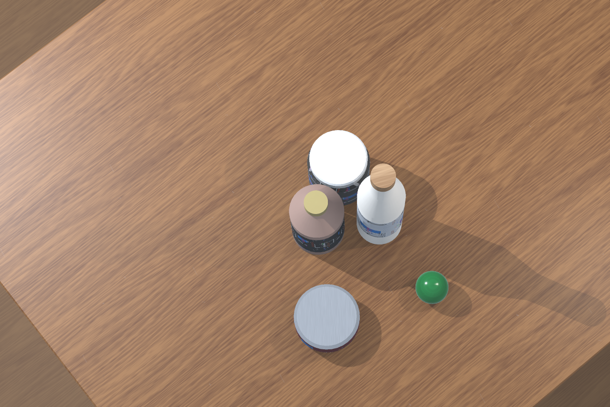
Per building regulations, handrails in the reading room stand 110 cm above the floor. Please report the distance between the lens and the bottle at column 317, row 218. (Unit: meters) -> 1.76 meters.
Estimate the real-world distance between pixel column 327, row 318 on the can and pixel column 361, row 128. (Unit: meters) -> 0.27 meters.
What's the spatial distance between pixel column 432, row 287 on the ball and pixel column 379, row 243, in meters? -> 0.1 meters.
